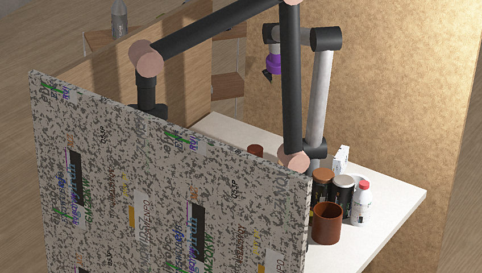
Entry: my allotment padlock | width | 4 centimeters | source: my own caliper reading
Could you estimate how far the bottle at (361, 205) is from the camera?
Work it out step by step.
Real size ≈ 5.2 cm
Edge pixels: (352, 202), (370, 204)
Apparent size = √((370 − 352)² + (204 − 202)²) = 18 px
Focal length ≈ 910 px
Depth = focal length × real size ÷ apparent size = 910 × 5.2 ÷ 18 = 262.9 cm
